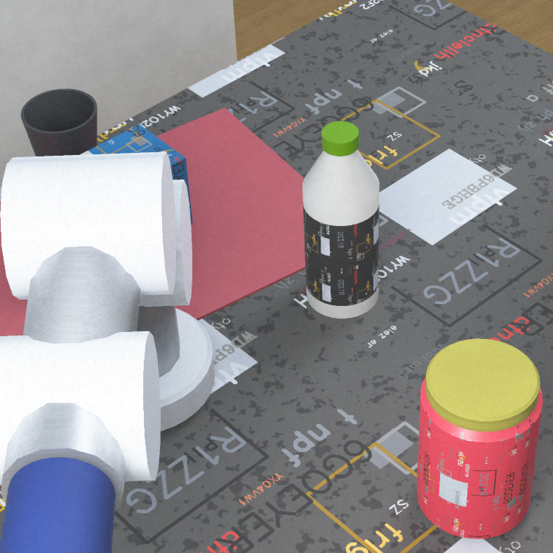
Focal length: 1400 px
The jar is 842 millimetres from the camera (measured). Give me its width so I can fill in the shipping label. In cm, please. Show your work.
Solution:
Depth = 84.2 cm, as given
Opposite edges: (419, 435), (536, 441)
Apparent span = sqrt((536 - 419)**2 + (441 - 435)**2) = 117 px
Actual span = depth * apparent span / focal length = 84.2 * 117 / 1400 = 7.0 cm
